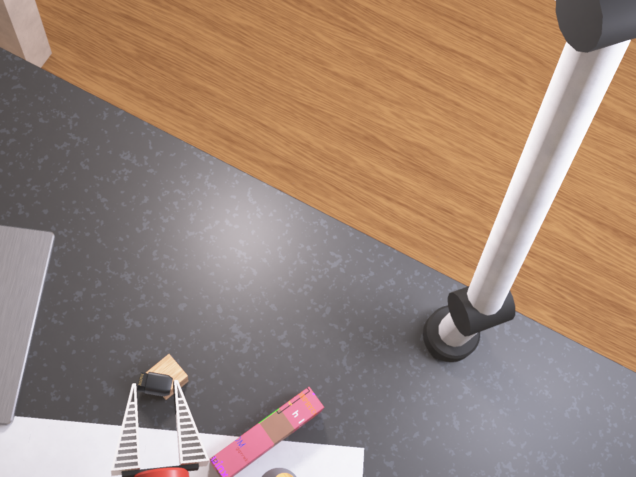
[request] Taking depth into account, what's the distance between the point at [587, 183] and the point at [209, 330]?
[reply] 1522 millimeters
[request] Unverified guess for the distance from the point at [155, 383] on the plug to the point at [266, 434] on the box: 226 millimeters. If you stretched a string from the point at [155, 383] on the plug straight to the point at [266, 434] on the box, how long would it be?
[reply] 248 millimeters
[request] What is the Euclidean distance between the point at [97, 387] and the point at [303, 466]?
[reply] 333 millimeters
